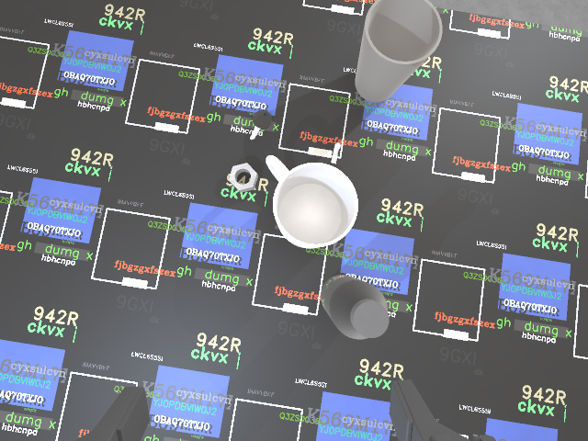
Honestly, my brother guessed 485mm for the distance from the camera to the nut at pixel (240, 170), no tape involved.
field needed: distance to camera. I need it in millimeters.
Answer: 430mm.
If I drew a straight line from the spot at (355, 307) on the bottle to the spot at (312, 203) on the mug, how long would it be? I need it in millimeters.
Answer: 180mm.
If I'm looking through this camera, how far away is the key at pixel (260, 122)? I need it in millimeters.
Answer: 445mm.
